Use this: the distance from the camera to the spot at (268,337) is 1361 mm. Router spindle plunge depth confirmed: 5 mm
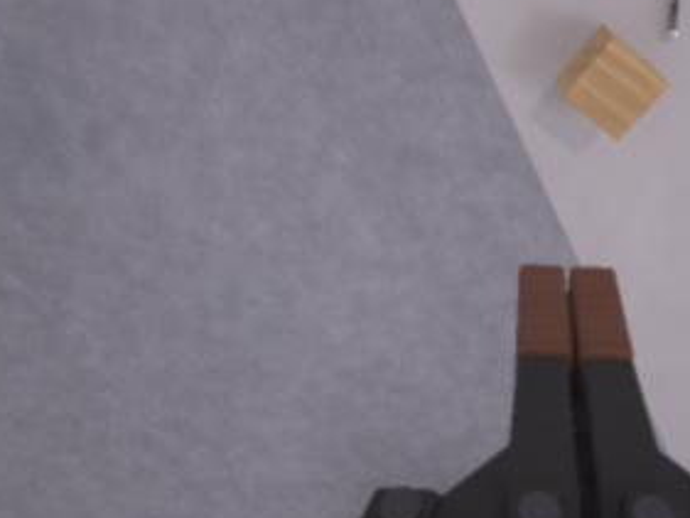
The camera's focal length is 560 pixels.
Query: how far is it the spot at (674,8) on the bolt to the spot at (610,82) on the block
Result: approximately 68 mm
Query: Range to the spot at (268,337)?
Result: 1361 mm
